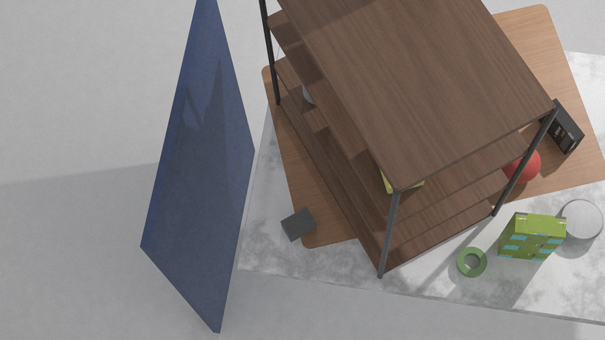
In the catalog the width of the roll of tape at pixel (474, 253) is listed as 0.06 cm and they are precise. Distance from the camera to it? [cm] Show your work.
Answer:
0.06 cm can't be right, so I'll go by the picture.
True size ≈ 5.7 cm
Endpoints: (460, 251), (482, 272)
Apparent size = √((482 − 460)² + (272 − 251)²) = 30 px
Focal length ≈ 870 px
Distance = focal length × true size / apparent size = 870 × 5.7 / 30 = 165.3 cm
